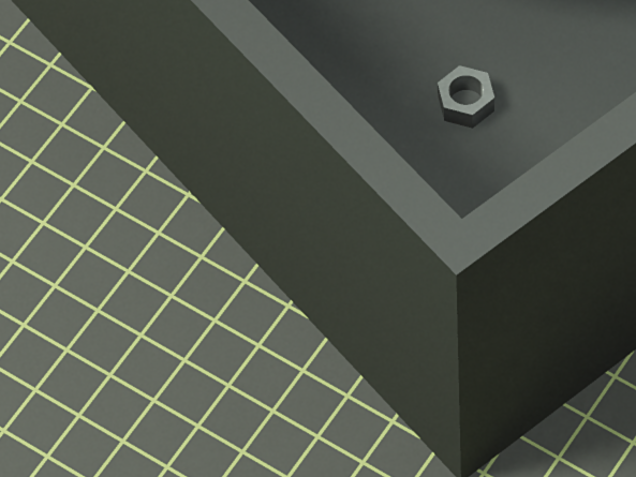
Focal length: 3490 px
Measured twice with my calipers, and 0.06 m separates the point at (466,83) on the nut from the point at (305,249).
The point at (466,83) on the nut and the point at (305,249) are 0.06 m apart.
